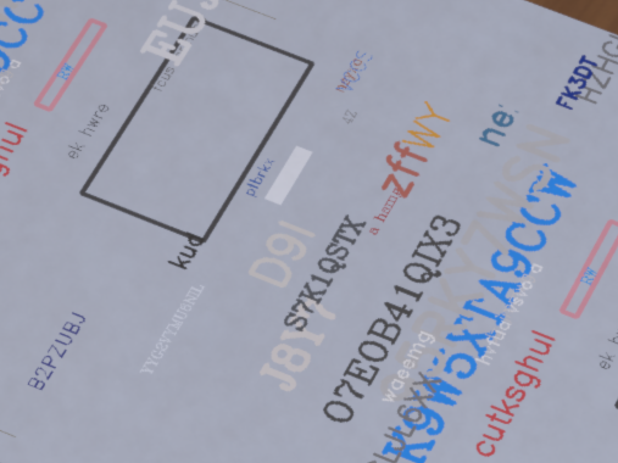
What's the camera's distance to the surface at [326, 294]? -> 65.9 cm.
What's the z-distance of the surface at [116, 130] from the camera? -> 67.6 cm.
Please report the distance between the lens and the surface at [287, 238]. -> 66.5 cm.
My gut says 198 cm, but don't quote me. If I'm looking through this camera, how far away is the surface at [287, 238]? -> 66.5 cm.
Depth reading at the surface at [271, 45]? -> 68.7 cm.
